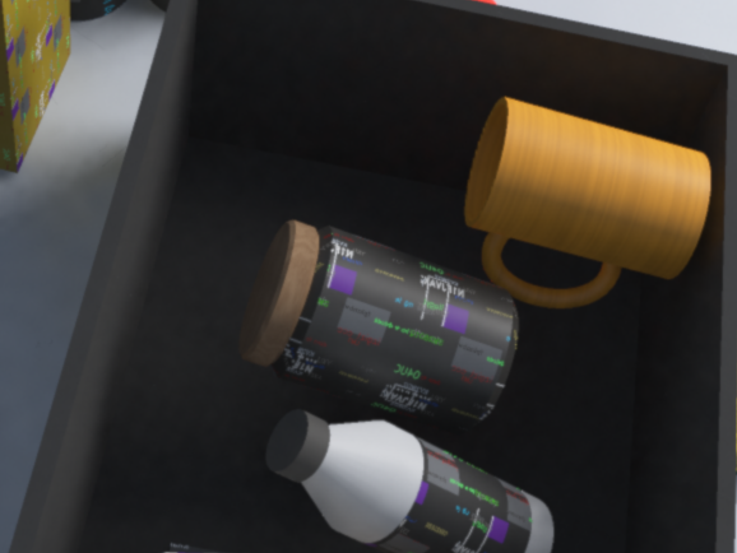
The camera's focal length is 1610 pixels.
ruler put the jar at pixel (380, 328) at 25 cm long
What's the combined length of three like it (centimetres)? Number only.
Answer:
75
